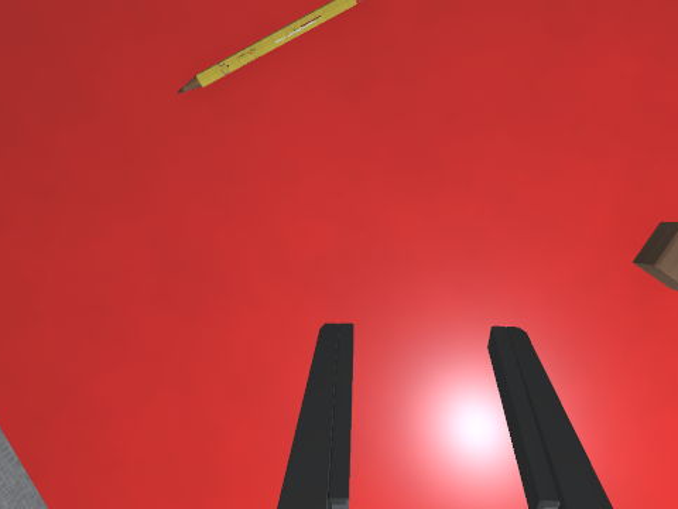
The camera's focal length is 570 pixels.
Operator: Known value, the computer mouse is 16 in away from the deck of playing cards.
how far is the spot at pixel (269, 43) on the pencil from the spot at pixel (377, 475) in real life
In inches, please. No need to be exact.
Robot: Somewhere around 11 in.
